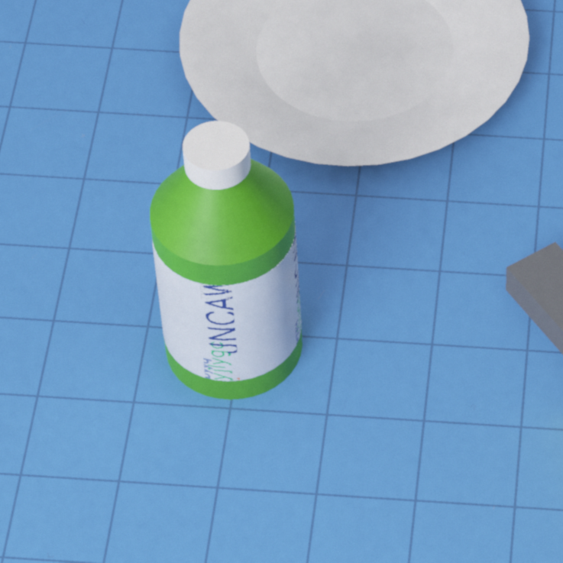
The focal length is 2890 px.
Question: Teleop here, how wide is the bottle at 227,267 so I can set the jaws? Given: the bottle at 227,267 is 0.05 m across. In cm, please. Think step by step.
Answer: Physical size: about 5.0 cm (from the question)
So the width is 5.0 cm.
